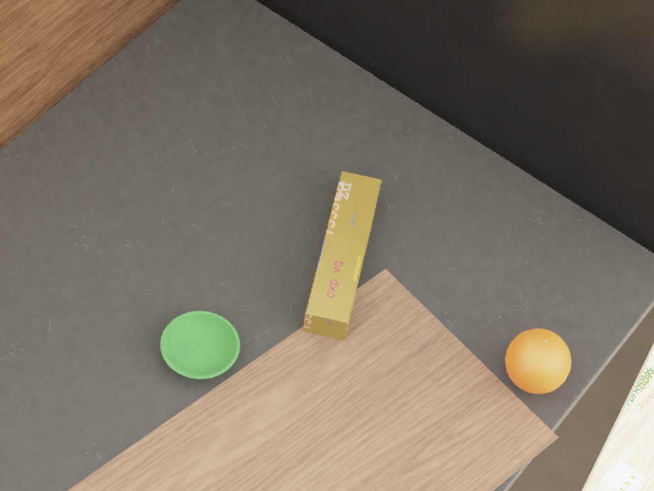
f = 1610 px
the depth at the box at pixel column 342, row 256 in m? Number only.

1.7

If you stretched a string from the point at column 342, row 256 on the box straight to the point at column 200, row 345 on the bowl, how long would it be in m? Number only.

0.18

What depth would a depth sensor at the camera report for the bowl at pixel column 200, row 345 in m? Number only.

1.66

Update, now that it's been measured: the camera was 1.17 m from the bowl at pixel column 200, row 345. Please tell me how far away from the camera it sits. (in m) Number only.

1.17

